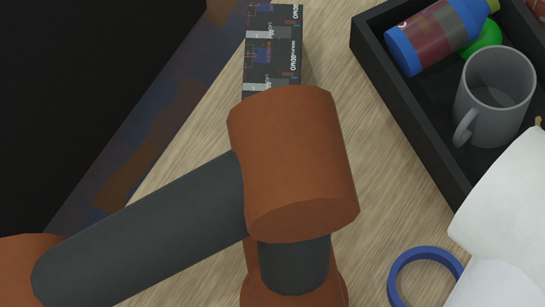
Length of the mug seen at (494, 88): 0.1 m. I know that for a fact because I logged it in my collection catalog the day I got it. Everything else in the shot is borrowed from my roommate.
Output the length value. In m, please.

0.1 m.

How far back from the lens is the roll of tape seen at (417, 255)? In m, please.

1.06 m.

